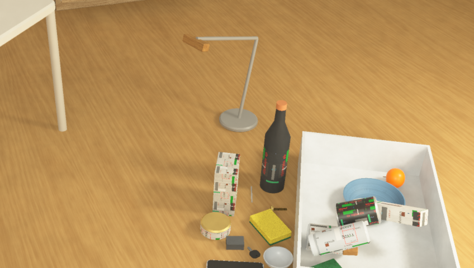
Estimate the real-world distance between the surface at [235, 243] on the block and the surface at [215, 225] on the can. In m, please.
about 0.08 metres
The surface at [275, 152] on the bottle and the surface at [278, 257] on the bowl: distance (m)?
about 0.31 metres
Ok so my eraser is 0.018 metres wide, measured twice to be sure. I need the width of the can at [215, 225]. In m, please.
about 0.08 metres
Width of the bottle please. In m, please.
about 0.07 metres
